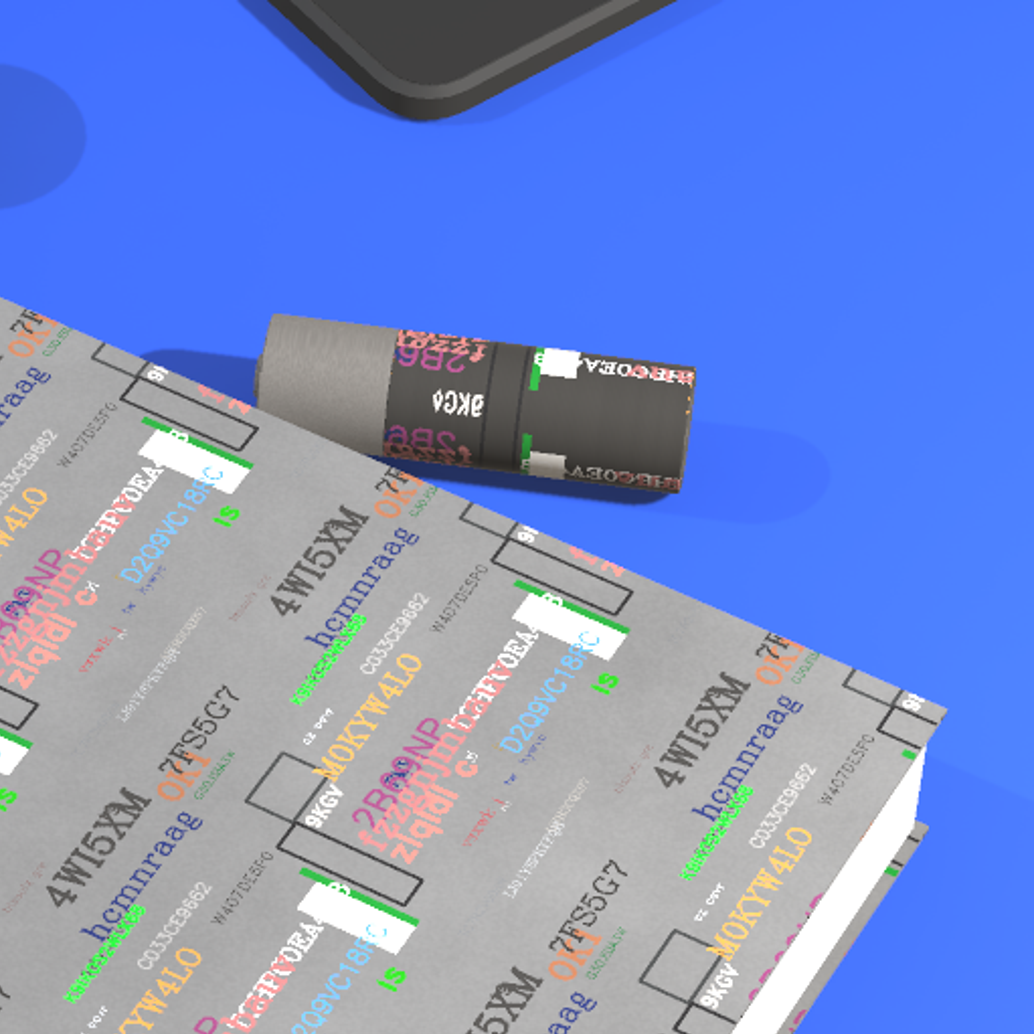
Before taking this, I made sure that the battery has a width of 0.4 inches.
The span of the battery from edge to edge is 0.4 inches.
